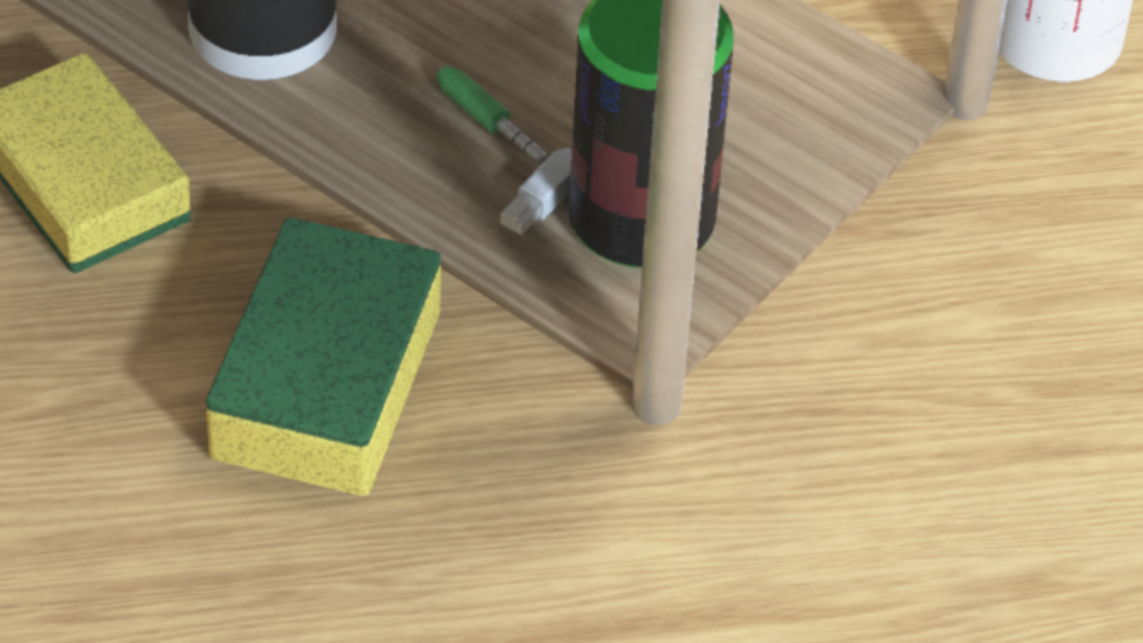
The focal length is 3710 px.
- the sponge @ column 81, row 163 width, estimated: 7 centimeters
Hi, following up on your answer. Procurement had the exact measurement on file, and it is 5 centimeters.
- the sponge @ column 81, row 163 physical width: 5 centimeters
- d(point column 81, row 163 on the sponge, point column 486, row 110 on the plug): 14 centimeters
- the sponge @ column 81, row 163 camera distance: 124 centimeters
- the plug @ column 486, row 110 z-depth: 127 centimeters
